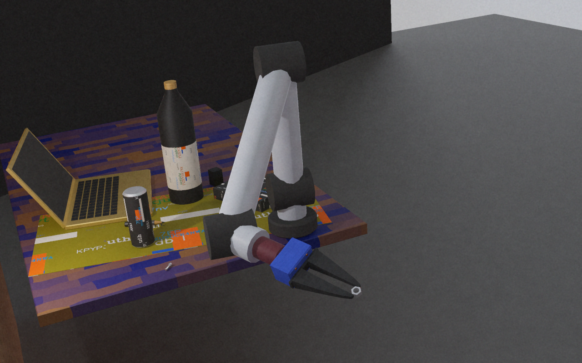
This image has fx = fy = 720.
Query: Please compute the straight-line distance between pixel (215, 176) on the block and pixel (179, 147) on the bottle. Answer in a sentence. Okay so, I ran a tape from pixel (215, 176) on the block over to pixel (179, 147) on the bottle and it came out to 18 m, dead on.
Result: About 18 cm, going by the photo. Is 18 m a typo?
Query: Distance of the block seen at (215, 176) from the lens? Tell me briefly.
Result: Roughly 193 cm from the viewpoint.
